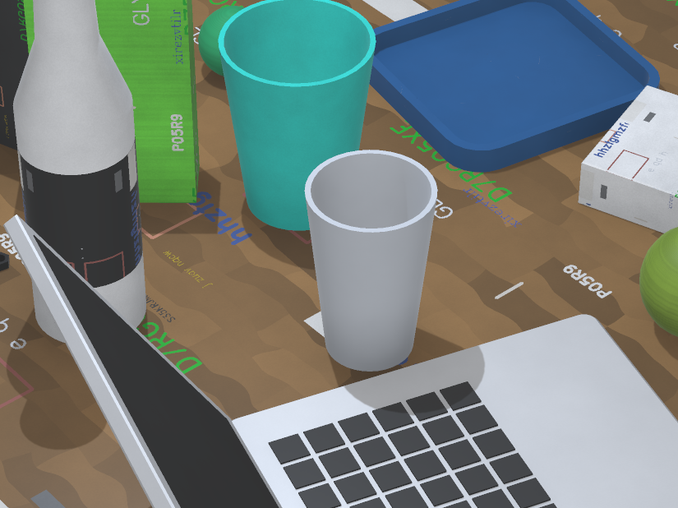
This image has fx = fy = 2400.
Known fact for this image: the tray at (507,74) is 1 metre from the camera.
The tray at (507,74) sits 1 metre from the camera.
